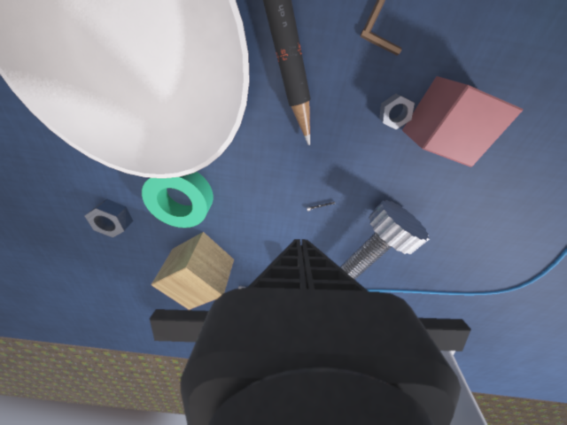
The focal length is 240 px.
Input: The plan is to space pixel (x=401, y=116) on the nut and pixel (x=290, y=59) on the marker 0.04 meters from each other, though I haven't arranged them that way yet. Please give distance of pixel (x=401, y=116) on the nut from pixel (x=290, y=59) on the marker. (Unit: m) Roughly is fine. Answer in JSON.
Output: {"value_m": 0.09}
